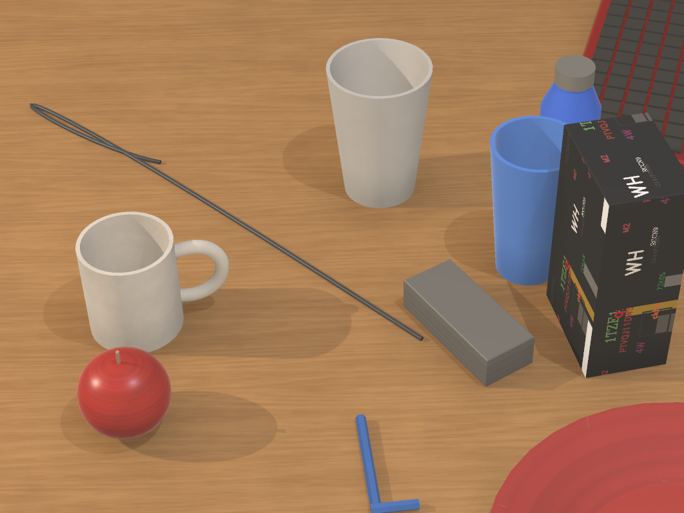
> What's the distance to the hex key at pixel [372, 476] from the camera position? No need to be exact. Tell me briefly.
I'd estimate 92 cm.
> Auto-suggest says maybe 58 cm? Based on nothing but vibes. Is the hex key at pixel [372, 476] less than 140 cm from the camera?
Yes
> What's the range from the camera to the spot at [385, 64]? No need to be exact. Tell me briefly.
Depth: 112 cm.
